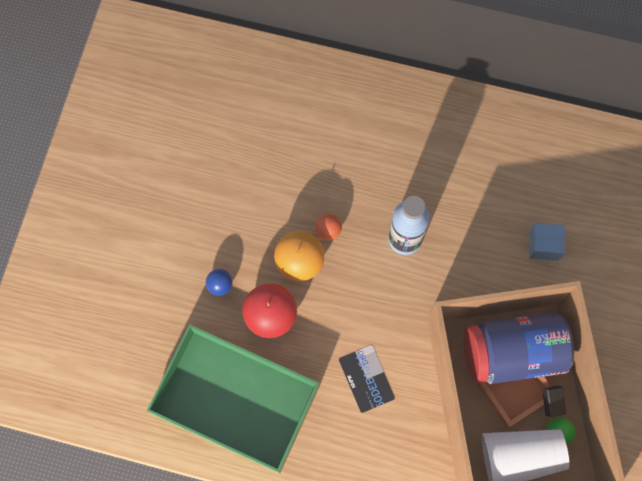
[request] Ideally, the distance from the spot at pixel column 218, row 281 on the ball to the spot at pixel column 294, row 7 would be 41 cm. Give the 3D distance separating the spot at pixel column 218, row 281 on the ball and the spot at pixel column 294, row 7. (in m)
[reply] 0.44 meters.
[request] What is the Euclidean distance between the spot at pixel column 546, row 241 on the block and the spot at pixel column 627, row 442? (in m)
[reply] 0.31 meters.
